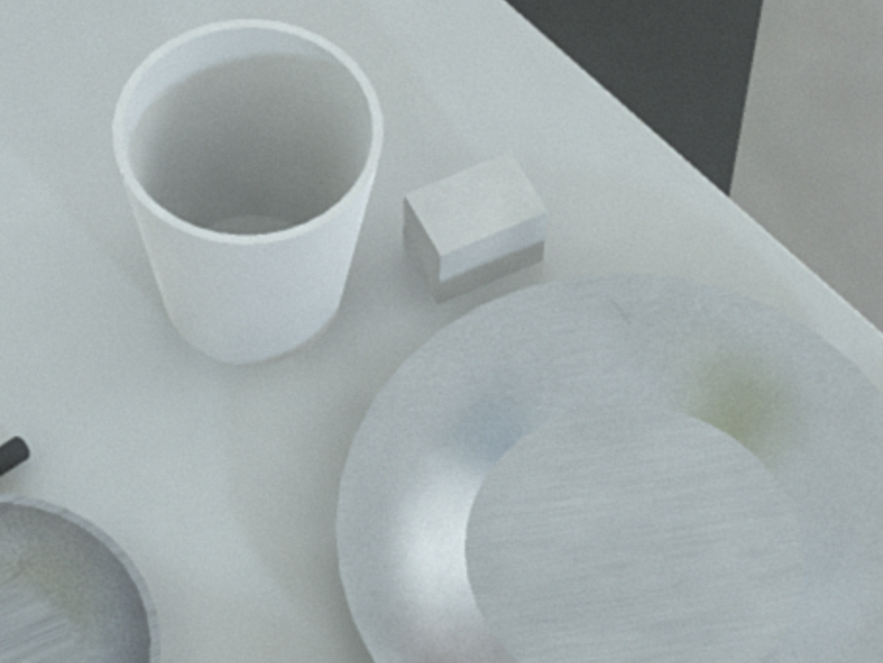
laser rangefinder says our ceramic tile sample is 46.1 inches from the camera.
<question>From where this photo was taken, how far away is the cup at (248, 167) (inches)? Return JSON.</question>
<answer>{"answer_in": 46.3}</answer>
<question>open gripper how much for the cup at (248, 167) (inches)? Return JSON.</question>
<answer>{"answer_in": 3}</answer>
